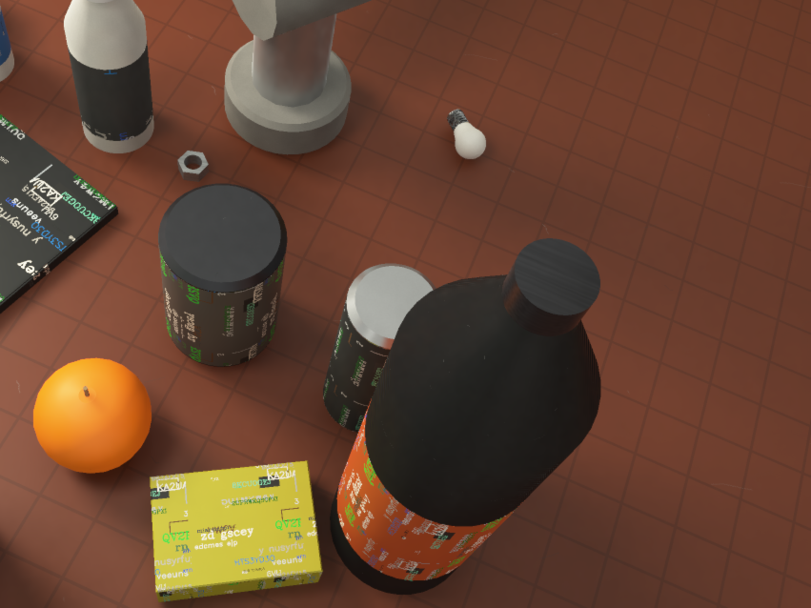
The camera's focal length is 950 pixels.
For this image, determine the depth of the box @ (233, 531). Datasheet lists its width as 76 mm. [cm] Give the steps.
Real size = 7.6 cm, as given
Endpoints: (153, 539), (315, 519)
Apparent size = √((315 − 153)² + (539 − 519)²) = 163 px
Distance = focal length × real size / apparent size = 950 × 7.6 / 163 = 44.3 cm
